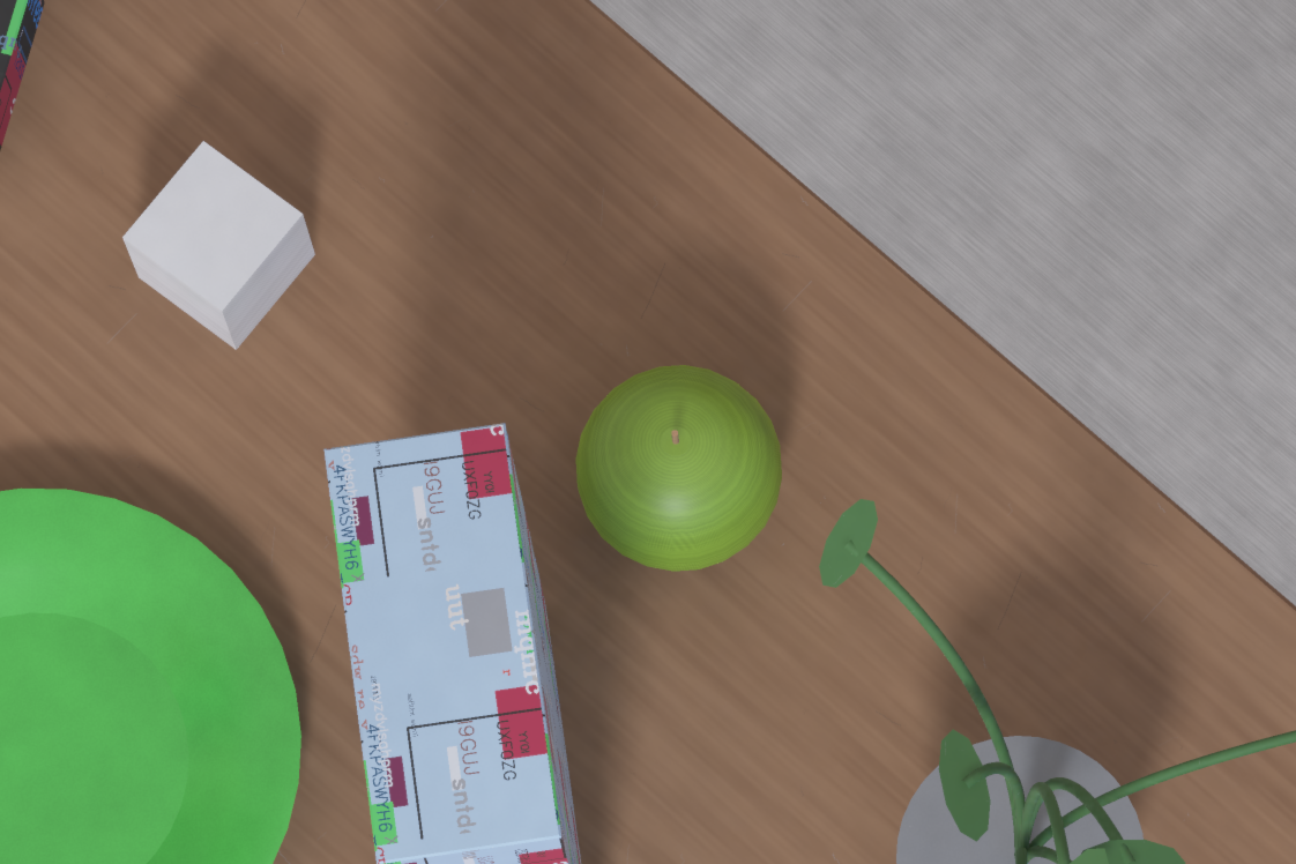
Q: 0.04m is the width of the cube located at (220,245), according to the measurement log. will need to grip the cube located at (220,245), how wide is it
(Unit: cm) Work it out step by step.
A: Real size ≈ 4.0 cm (from the question)
Answer: 4.0 cm
